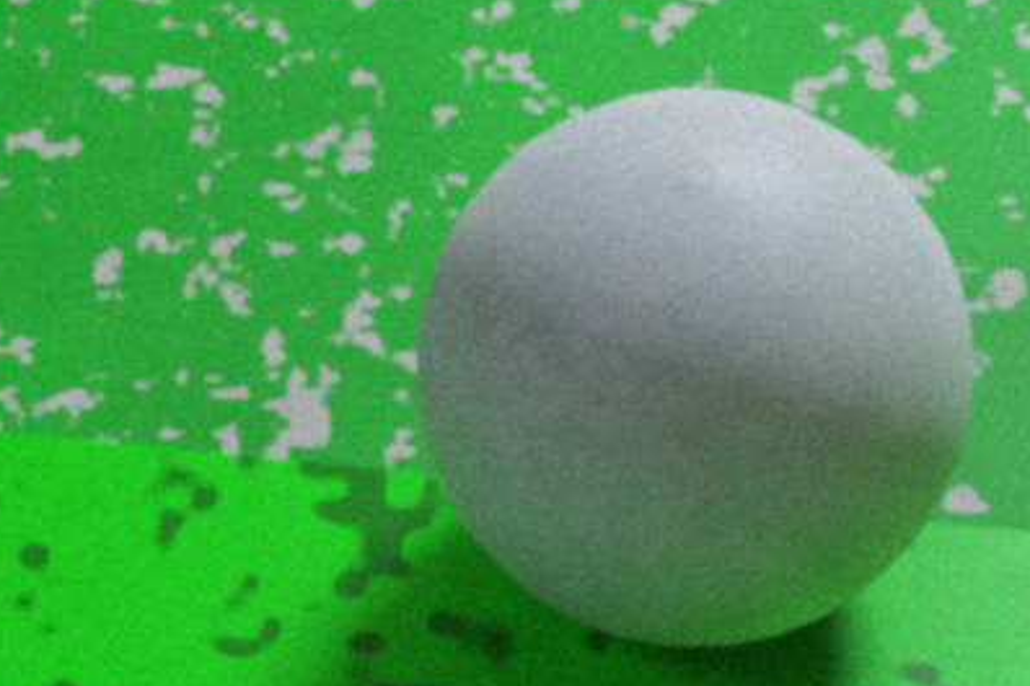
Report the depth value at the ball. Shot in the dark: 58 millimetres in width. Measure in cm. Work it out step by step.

Actual size: about 4.6 cm
Edge pixels: (417, 366), (974, 366)
Size in pixels = 974 - 417 = 557 px
Focal length: about 4140 px
Distance = focal length * actual size / size in pixels = 4140 * 4.6 / 557 = 34.2 cm
